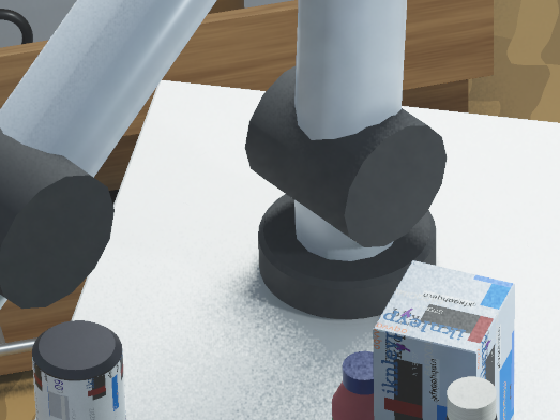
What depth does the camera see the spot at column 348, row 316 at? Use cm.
371 cm

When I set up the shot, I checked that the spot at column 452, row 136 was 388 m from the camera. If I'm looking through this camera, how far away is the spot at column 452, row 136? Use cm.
Roughly 388 cm. The 388 m figure must have the wrong number or unit.

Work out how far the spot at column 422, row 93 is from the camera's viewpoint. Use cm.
481 cm

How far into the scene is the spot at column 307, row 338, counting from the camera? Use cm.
370 cm

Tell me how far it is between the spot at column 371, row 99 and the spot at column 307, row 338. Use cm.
19 cm

